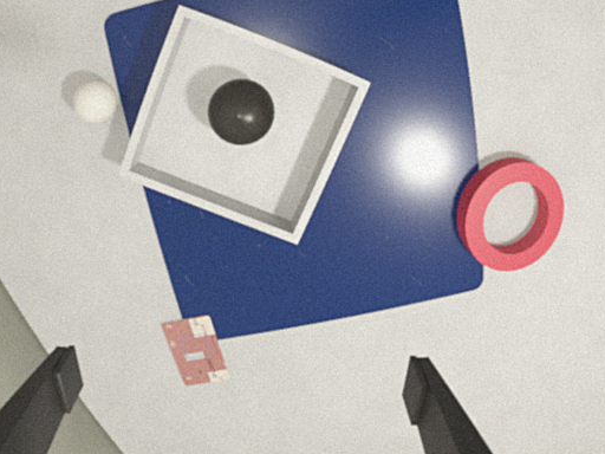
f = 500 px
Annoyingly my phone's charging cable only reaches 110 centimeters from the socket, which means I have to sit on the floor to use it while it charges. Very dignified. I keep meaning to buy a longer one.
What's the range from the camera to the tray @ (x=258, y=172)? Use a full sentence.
In camera coordinates, the tray @ (x=258, y=172) has a depth of 45.4 centimeters.
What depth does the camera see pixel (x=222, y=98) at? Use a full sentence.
Relative to the camera, pixel (x=222, y=98) sits at a depth of 38.1 centimeters.
